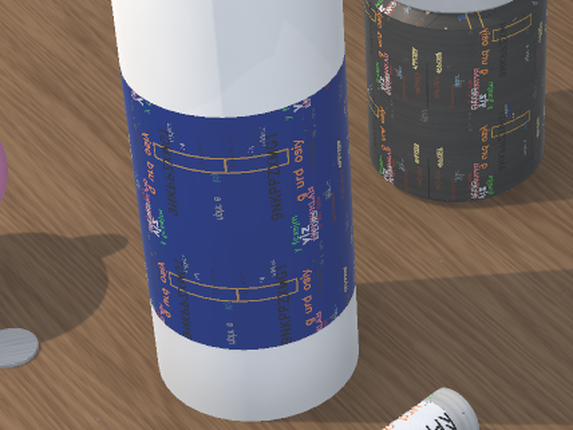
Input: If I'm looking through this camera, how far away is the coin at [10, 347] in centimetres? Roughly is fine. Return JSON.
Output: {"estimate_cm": 91}
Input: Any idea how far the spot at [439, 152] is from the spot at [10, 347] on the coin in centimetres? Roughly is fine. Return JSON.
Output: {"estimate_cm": 22}
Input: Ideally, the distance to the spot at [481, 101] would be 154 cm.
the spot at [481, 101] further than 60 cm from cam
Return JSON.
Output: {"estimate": true}
